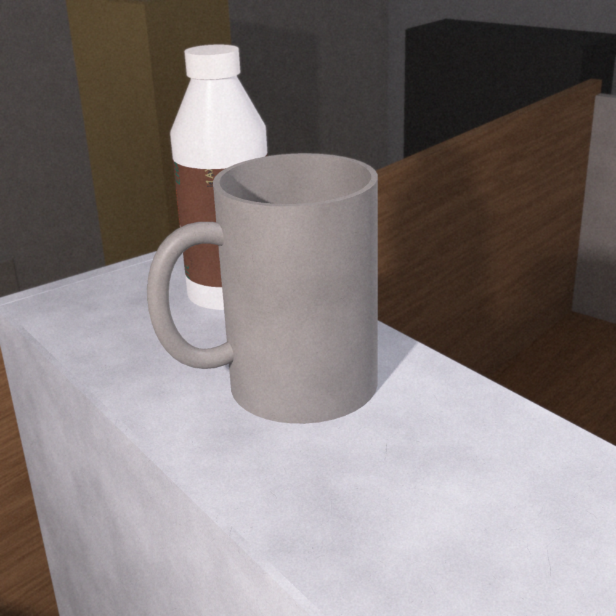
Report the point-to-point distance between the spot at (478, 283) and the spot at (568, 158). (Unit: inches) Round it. 13
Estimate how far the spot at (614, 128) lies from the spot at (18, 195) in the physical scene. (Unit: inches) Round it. 91
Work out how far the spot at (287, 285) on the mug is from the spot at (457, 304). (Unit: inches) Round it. 41
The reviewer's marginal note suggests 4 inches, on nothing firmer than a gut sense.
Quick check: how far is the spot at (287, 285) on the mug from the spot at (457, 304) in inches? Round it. 41
